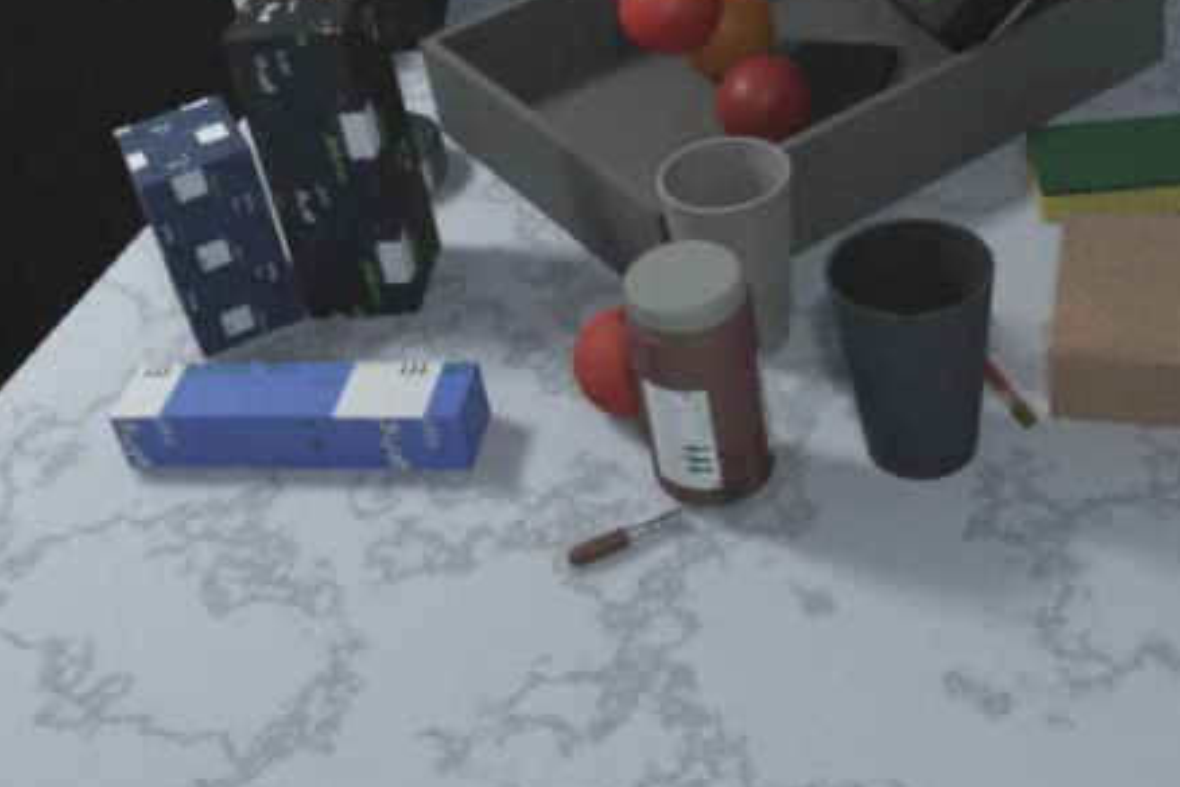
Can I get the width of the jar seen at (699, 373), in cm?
5.9 cm
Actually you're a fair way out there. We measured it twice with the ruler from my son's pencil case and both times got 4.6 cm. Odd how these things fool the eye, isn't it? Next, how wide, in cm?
4.6 cm
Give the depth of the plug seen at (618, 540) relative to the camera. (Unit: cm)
62.5 cm
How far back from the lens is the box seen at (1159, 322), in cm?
63.7 cm
